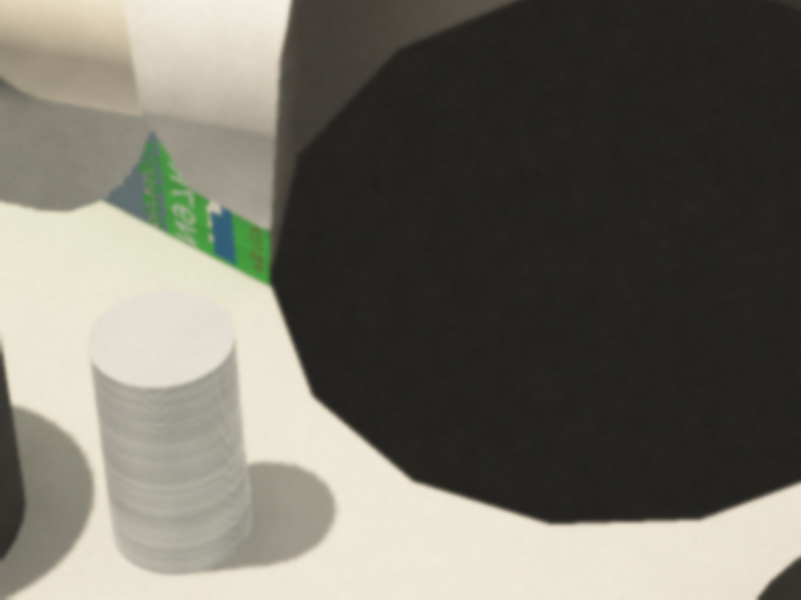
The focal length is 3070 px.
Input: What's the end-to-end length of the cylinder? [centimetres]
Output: around 8.7 centimetres
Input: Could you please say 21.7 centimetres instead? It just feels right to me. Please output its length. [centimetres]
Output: around 8.7 centimetres
